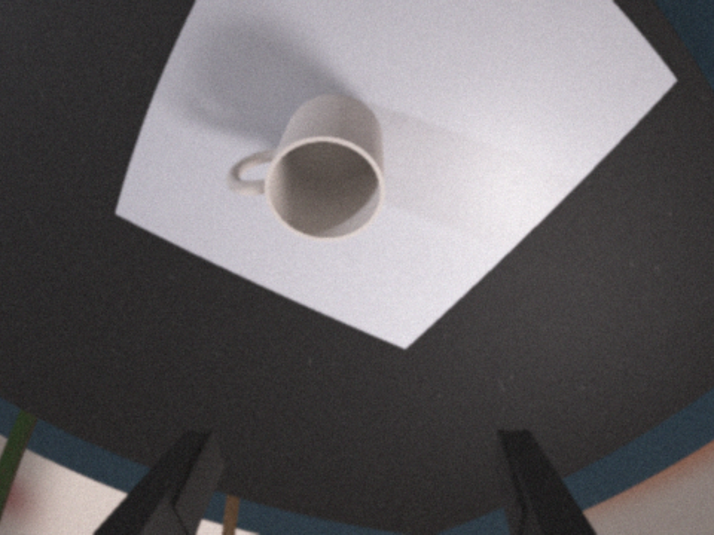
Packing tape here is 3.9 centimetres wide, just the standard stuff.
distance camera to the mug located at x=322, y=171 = 35.1 centimetres
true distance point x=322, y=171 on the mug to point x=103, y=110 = 20.1 centimetres
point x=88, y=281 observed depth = 44.5 centimetres
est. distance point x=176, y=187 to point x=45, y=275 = 24.3 centimetres
